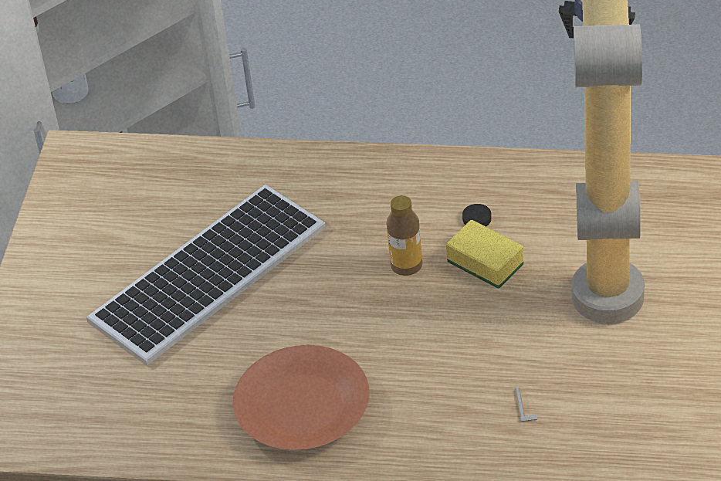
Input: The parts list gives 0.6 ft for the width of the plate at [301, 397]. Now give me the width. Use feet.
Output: 0.6 ft
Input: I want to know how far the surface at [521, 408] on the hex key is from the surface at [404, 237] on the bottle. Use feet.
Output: 1 ft
